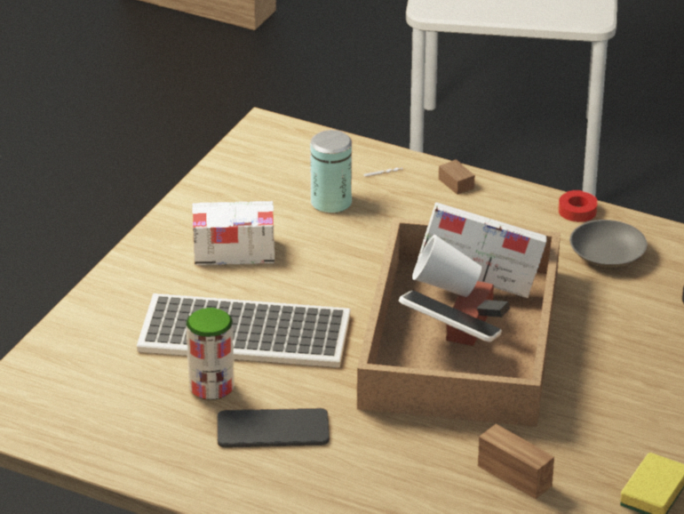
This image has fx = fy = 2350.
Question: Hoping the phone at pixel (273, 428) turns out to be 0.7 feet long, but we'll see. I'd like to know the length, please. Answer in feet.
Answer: approx. 0.5 feet

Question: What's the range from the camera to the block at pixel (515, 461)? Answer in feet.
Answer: approx. 10.5 feet

